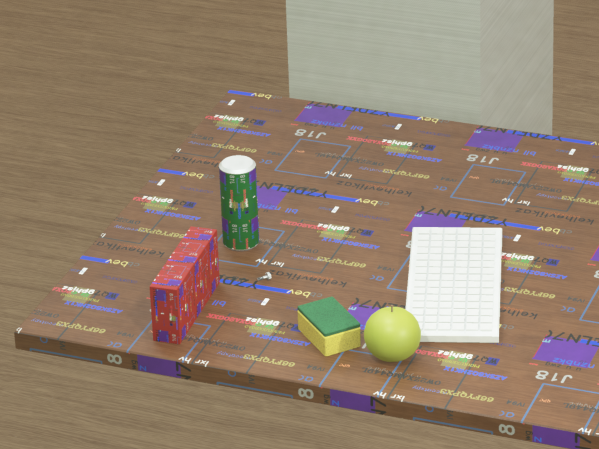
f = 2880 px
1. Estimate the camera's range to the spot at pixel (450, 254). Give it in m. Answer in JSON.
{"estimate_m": 4.12}
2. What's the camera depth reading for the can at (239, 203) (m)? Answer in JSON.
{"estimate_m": 4.14}
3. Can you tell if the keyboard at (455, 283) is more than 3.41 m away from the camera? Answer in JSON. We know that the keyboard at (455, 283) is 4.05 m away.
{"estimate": true}
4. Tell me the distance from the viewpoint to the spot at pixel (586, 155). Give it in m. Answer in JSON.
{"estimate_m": 4.41}
